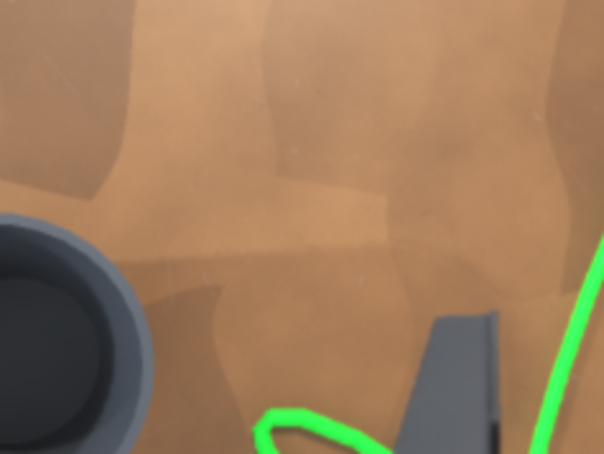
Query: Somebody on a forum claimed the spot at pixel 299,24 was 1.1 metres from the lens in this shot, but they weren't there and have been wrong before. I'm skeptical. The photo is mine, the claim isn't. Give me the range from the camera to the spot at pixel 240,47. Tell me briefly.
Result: Looks like 0.448 metres.
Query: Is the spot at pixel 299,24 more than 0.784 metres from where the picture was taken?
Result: No
